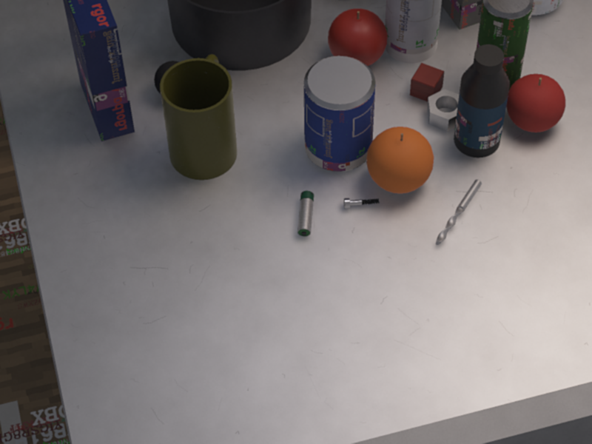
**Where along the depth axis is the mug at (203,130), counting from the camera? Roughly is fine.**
approx. 1.4 meters

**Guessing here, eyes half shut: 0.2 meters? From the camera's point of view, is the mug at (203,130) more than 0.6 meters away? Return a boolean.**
true

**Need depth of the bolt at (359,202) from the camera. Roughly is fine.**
approx. 1.5 meters

